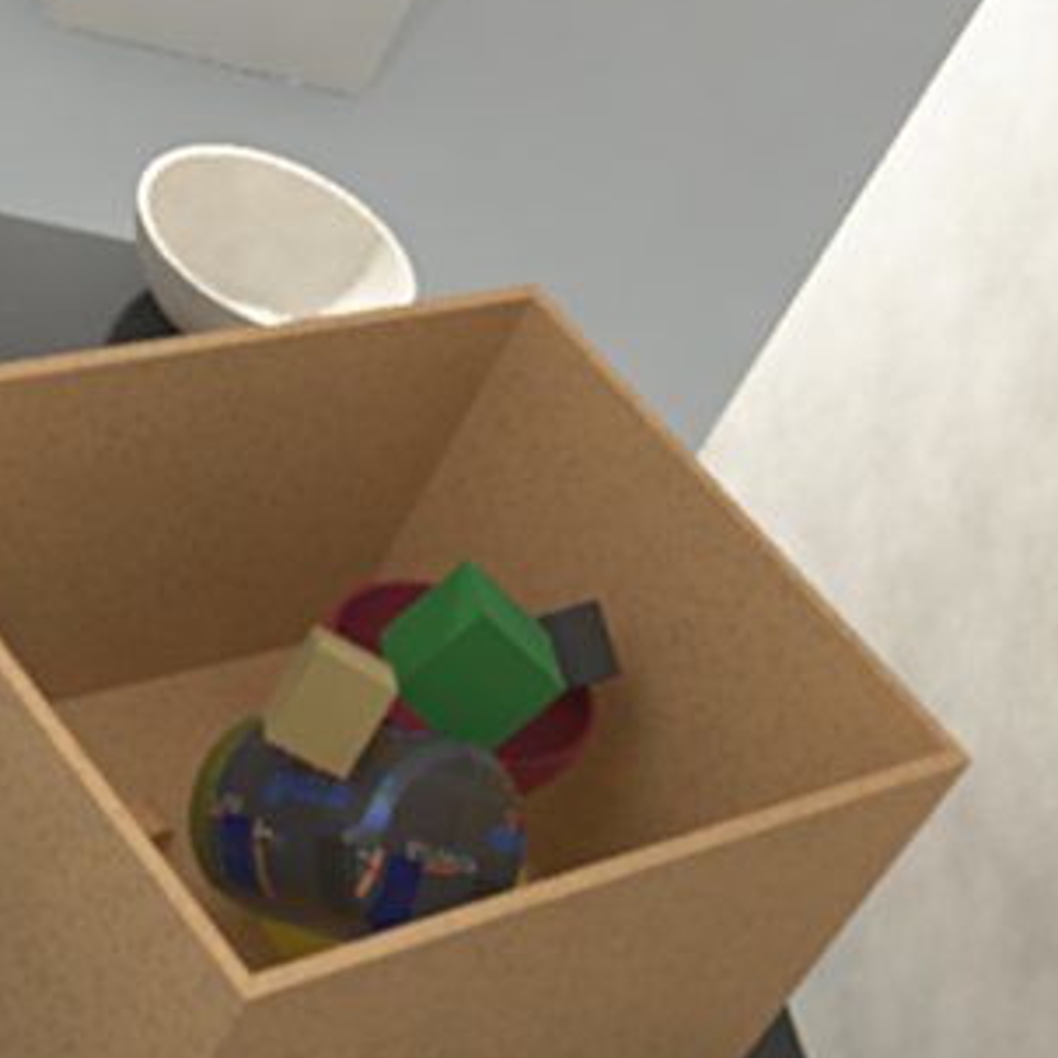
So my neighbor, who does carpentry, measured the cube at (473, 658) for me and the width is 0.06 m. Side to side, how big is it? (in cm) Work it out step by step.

Physical span: about 6.0 cm (your figure)
Answer: 6.0 cm
